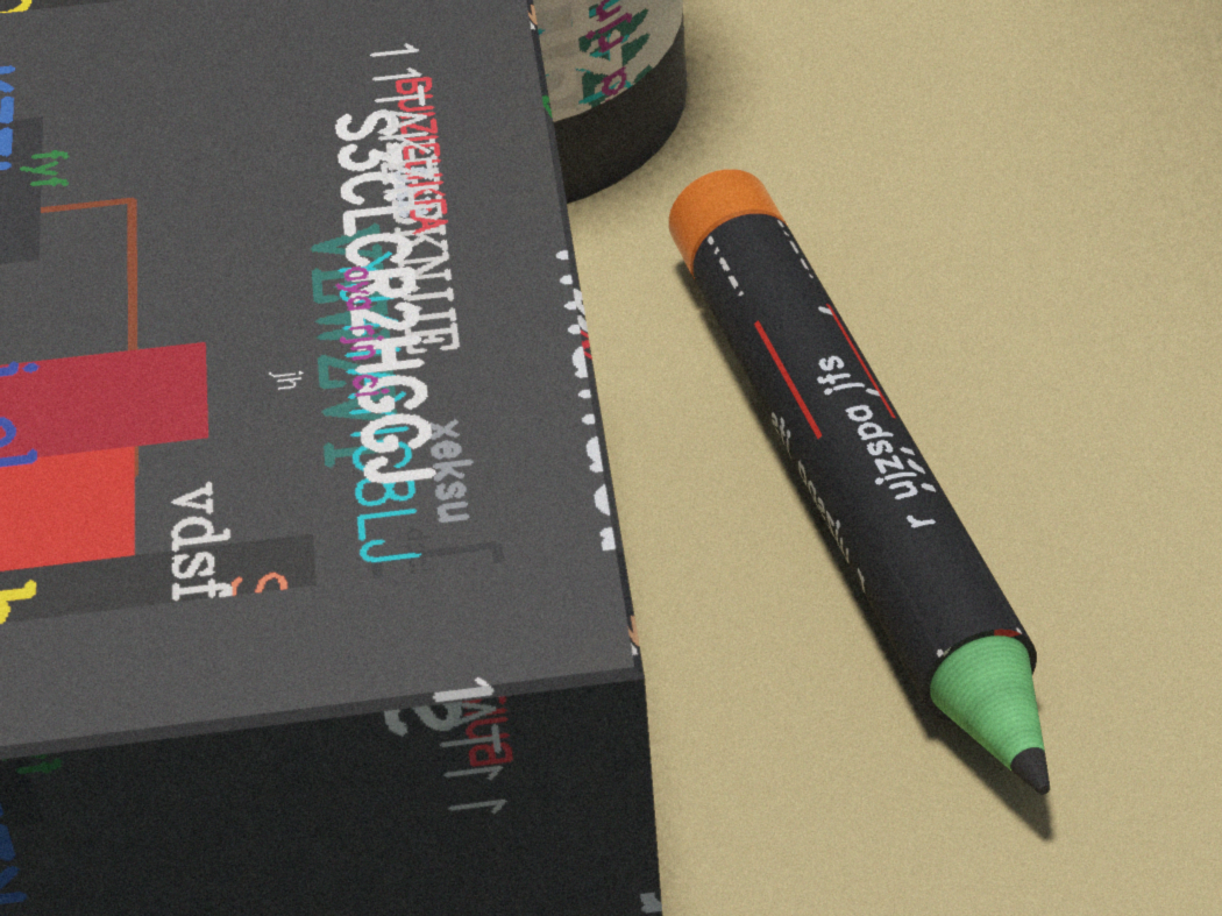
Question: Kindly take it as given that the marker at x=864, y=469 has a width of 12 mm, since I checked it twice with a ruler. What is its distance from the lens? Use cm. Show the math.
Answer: Real span ≈ 1.2 cm (given)
Edges: (822, 515), (922, 456)
Span in the image = √((922 − 822)² + (515 − 456)²) = 116 px
Focal length ≈ 3220 px
Distance from the camera = focal length × real span ÷ span in the image = 3220 × 1.2 ÷ 116 = 33.3 cm
